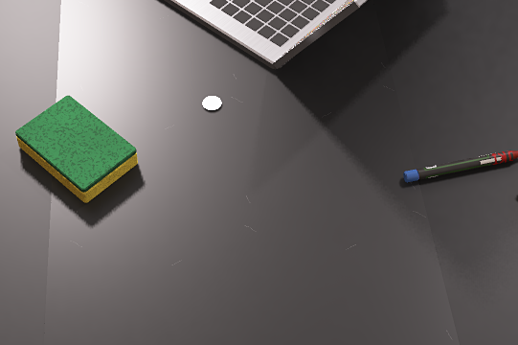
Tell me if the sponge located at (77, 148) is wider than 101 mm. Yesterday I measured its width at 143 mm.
yes
